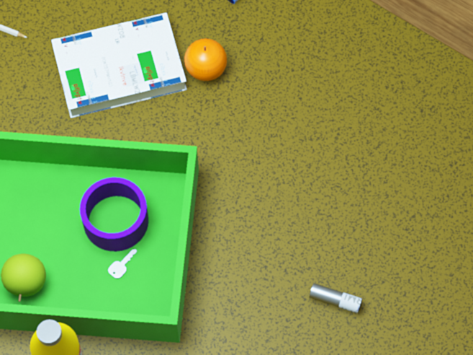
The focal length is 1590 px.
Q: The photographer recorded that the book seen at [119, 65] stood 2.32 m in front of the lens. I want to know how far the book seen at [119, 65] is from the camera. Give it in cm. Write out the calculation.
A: Depth ≈ 232.0 cm (as stated)
So the depth is 232.0 cm.
